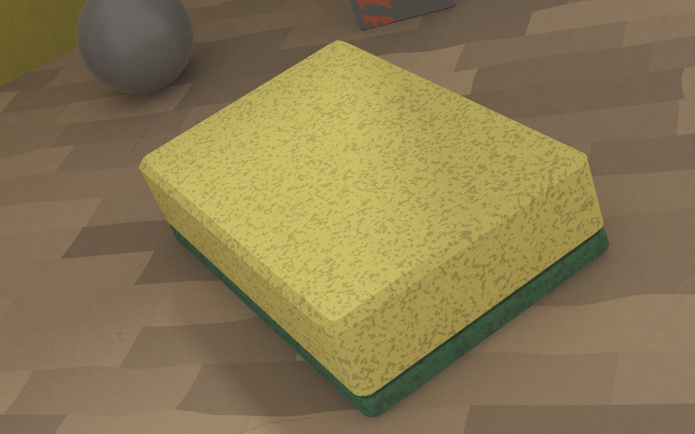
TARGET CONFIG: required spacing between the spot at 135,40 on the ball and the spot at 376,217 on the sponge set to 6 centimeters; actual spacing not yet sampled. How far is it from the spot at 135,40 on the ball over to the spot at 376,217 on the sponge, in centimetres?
17 centimeters
